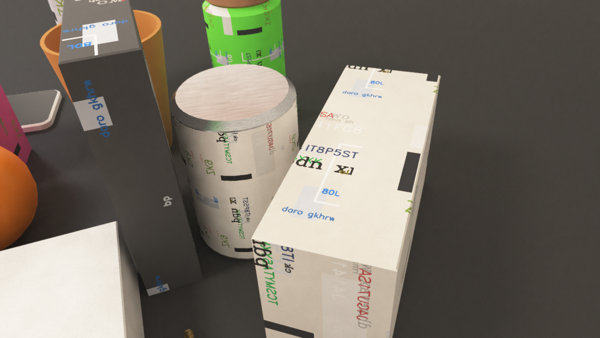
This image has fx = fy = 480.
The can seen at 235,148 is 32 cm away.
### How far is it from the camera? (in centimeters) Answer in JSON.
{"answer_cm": 32}

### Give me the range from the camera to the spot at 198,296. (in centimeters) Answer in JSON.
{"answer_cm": 37}

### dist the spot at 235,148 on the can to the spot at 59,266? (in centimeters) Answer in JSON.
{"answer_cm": 14}

